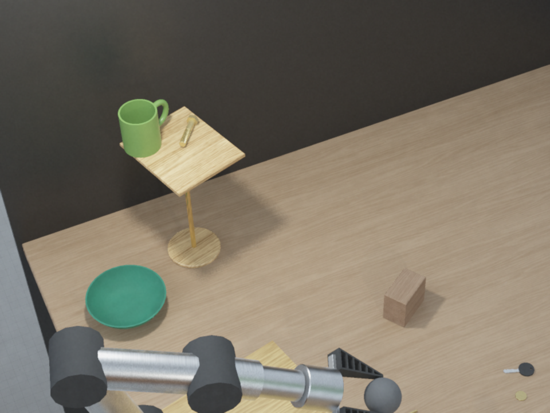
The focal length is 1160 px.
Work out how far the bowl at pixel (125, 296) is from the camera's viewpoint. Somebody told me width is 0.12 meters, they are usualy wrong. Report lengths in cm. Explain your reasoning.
Real size ≈ 14.7 cm
Edges: (85, 296), (165, 296)
Size in the image = 165 − 85 = 80 px
Distance = focal length × real size ÷ size in the image = 1160 × 14.7 ÷ 80 = 213.2 cm
